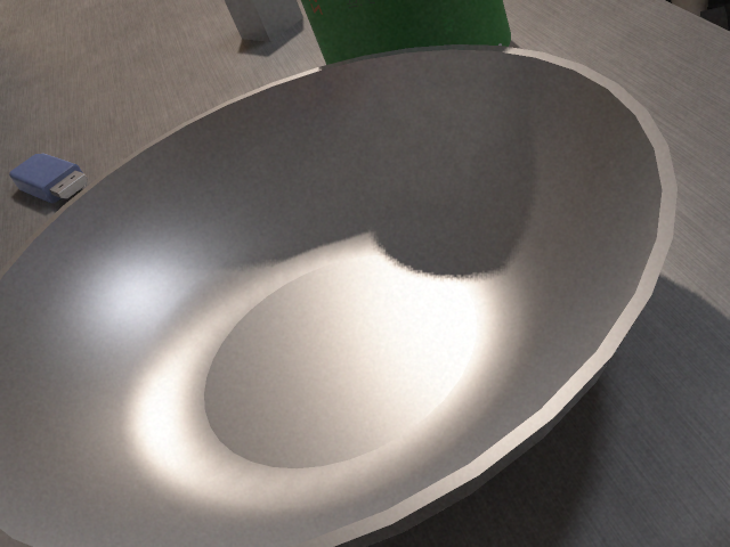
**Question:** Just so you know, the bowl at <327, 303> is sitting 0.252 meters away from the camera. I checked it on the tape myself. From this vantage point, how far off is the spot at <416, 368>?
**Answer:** It's 0.22 meters away.

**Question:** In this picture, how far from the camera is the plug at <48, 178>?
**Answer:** 0.372 meters from the camera.

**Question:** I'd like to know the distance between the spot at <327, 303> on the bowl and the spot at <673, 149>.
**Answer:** I get 0.112 meters.

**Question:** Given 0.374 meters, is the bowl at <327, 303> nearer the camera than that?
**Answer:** yes

